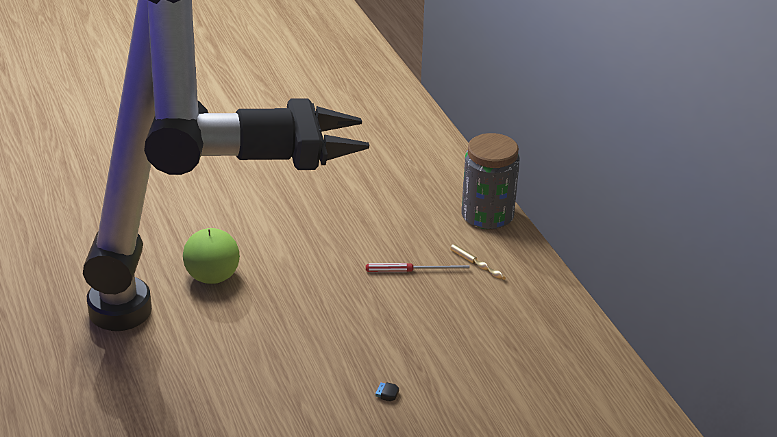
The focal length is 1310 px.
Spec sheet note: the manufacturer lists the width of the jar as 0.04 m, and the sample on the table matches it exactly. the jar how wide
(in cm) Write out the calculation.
Actual span = 4.0 cm (your figure)
No estimate is needed, so the answer is 4.0 cm.
